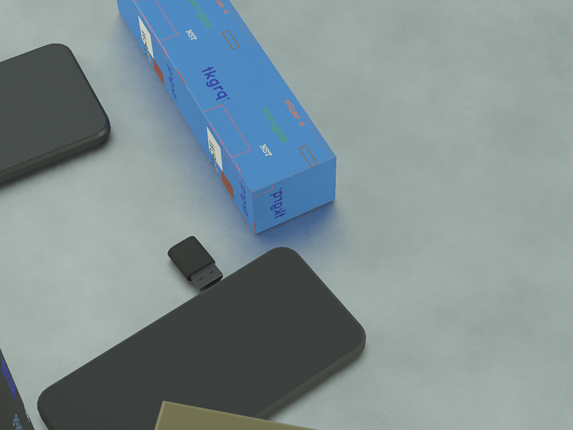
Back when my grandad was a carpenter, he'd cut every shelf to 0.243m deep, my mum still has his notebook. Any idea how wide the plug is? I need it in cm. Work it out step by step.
Distance ≈ 62.4 cm
Edges: (183, 274), (208, 253)
Size in pixels = √((208 - 183)² + (274 - 253)²) = 33 px
Focal length ≈ 1240 px
True size = distance · size in pixels / focal length = 62.4 · 33 / 1240 = 1.7 cm
